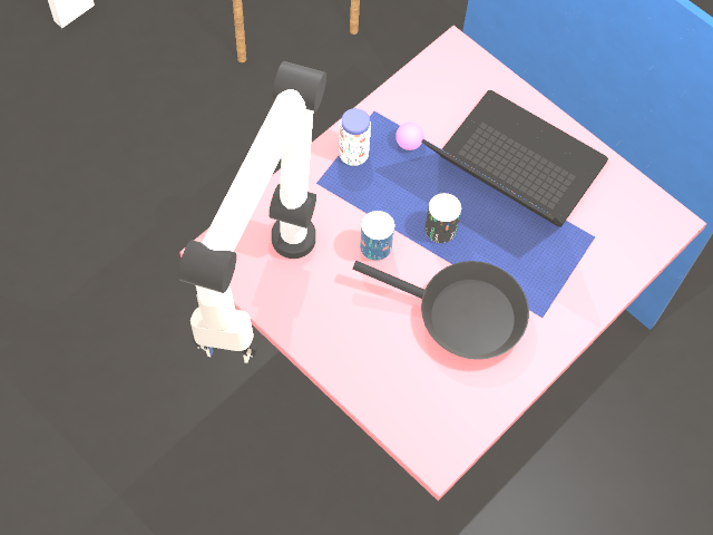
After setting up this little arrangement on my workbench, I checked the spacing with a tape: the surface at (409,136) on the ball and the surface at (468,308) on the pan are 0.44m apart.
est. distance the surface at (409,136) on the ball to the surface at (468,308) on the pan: 0.44m
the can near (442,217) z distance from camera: 2.66m
